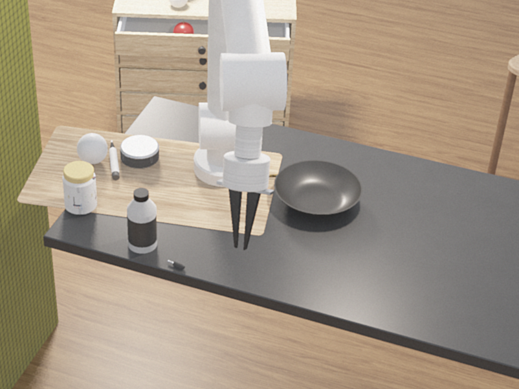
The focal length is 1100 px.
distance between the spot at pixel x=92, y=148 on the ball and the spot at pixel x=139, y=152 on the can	0.3 ft
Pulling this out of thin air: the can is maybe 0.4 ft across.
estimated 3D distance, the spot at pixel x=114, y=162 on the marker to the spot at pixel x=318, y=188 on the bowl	1.4 ft
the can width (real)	0.3 ft
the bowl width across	0.6 ft
